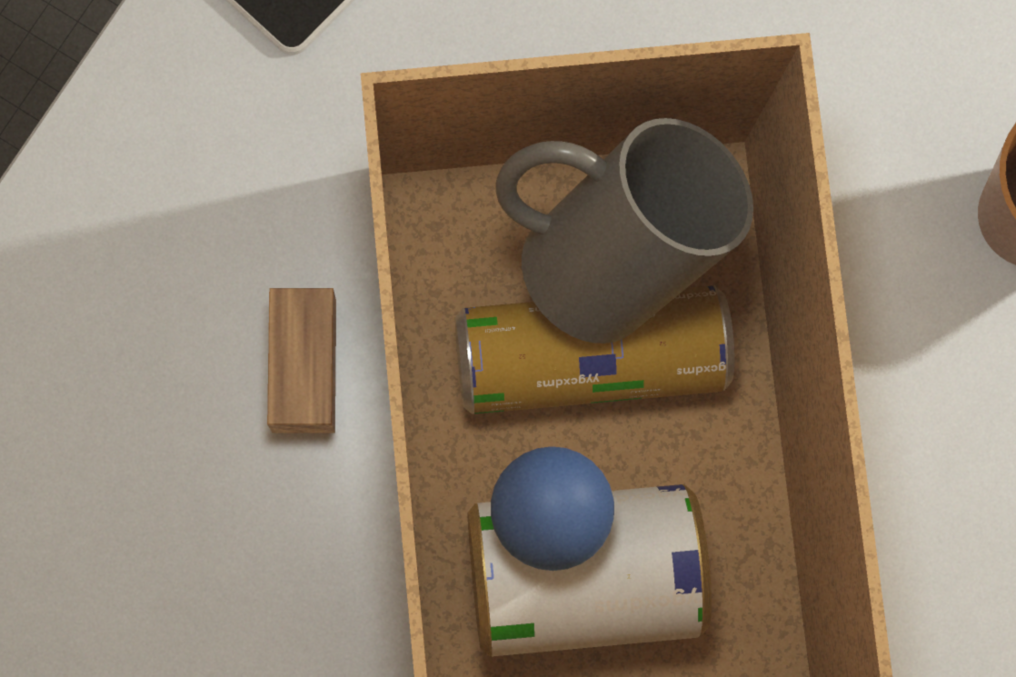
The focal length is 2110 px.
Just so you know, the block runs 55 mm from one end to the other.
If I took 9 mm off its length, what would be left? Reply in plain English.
Going by the figure you gave, it's 46 mm.
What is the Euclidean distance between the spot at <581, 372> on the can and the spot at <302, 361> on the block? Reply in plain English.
It comes to 106 mm.
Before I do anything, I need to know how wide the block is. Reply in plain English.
25 mm
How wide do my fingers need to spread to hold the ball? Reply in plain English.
42 mm wide.
